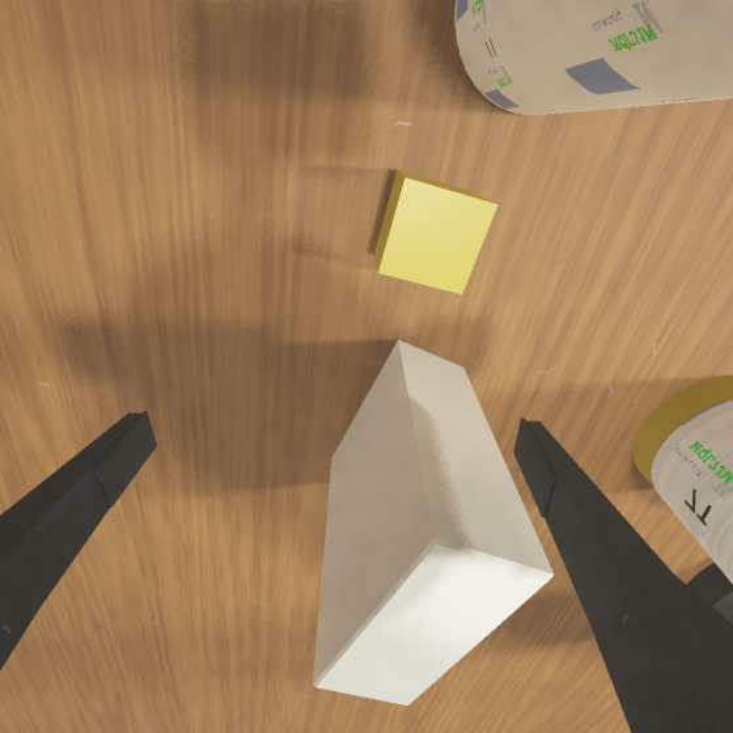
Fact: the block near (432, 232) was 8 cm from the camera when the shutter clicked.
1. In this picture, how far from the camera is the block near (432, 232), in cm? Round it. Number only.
8
